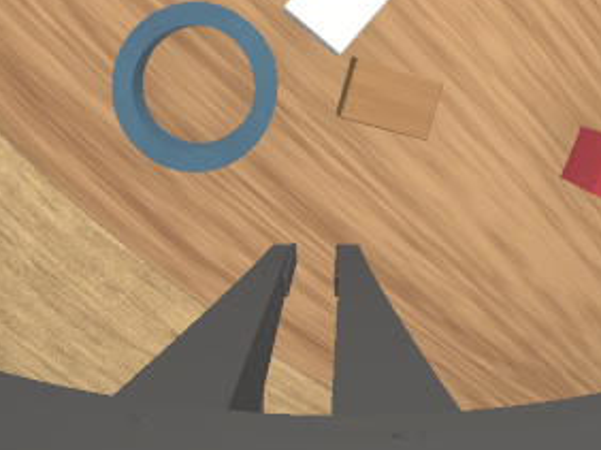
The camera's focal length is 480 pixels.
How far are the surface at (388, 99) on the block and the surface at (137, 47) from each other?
Going straight from the surface at (388, 99) on the block to the surface at (137, 47) covers 0.16 m.
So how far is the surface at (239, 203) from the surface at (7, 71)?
A straight line from the surface at (239, 203) to the surface at (7, 71) would be 0.19 m long.
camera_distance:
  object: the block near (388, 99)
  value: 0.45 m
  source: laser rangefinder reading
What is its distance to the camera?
The z-distance from the camera to the block near (388, 99) is 0.45 m.
